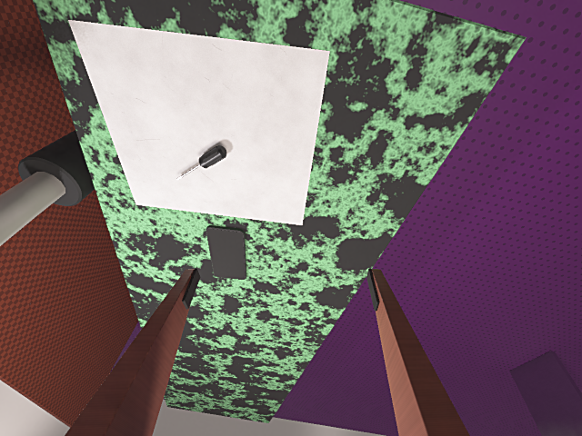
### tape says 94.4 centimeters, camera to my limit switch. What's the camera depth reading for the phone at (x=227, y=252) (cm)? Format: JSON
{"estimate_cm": 49.6}

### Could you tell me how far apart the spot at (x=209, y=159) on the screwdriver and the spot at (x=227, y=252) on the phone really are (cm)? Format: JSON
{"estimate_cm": 19.8}

